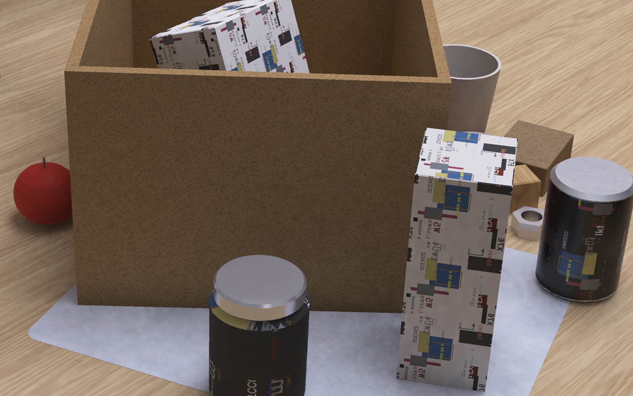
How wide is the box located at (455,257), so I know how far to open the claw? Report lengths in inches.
2.8 in.

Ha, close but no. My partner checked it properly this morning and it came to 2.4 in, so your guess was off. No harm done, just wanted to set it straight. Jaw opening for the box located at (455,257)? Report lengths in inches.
2.4 in.

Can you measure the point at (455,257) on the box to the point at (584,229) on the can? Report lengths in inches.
6.1 in.

